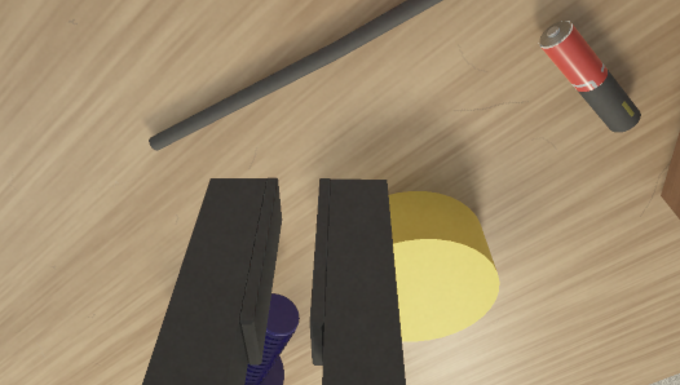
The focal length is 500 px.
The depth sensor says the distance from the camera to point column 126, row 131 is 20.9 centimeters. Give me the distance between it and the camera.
20.9 centimeters
